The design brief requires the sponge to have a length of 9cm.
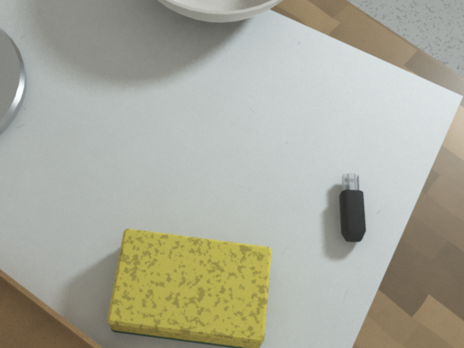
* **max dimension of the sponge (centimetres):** 10
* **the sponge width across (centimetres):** 7
